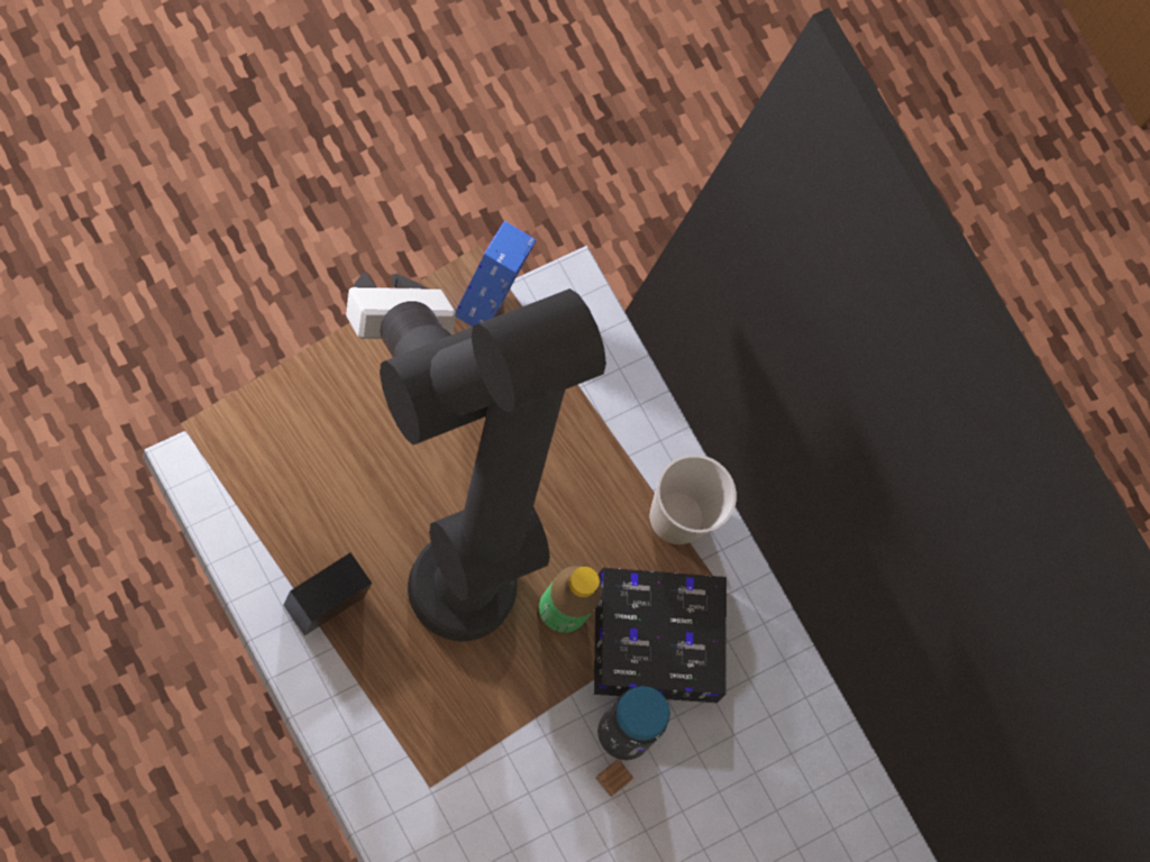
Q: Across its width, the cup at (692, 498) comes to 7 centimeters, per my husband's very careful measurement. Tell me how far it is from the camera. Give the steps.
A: Physical span = 7.0 cm (your figure)
Opposite edges: (651, 517), (729, 476)
Span in pixels = sqrt((729 - 651)**2 + (517 - 476)**2) = 88 px
Focal length ~ 3500 px
Depth = focal length * physical span / span in pixels = 3500 * 7.0 / 88 = 278.4 cm
